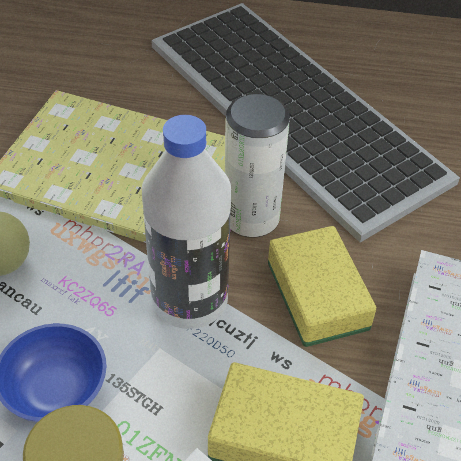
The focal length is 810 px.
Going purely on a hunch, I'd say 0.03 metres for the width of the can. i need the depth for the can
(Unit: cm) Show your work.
Physical span ≈ 5.1 cm
Opposite edges: (225, 164), (284, 167)
Span in the image = √((284 - 225)² + (167 - 164)²) = 59 px
Depth = focal length × physical span / span in the image = 810 × 5.1 / 59 = 70.0 cm
